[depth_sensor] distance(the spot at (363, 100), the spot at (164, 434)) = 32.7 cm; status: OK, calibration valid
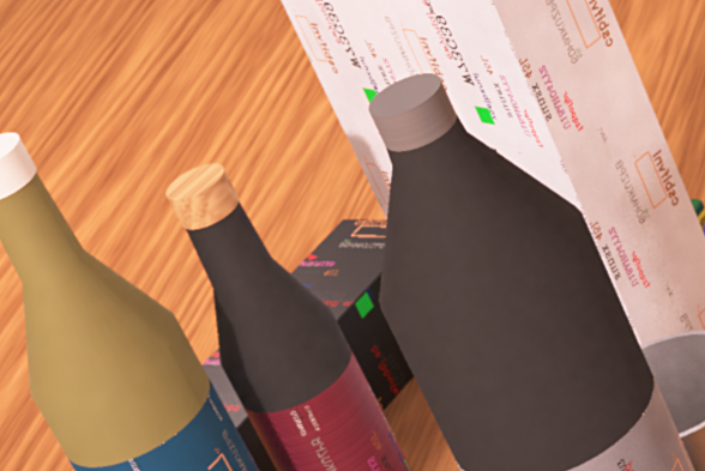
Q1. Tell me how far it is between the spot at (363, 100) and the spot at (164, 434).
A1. That's given as 32.7 cm.

